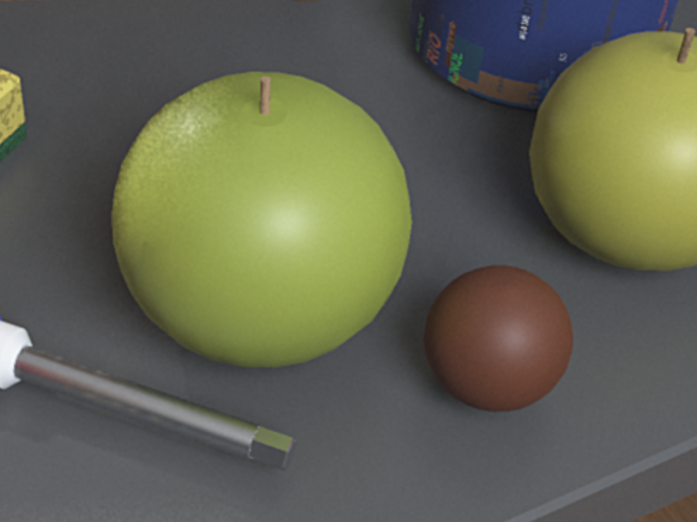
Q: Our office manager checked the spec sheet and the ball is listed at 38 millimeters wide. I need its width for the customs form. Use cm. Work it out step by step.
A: Actual span = 3.8 cm (your figure)
There's nothing to calculate: the width is 3.8 cm.
